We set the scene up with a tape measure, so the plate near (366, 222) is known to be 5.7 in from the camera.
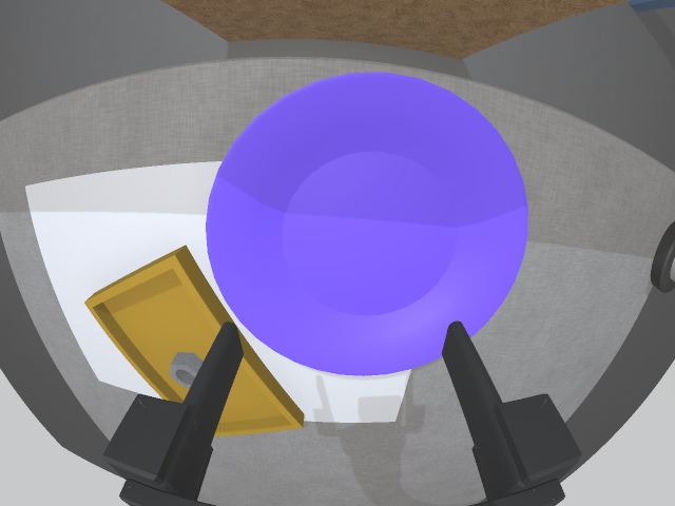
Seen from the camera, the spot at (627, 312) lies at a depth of 7.1 in.
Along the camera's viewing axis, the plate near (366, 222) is 5.7 in out.
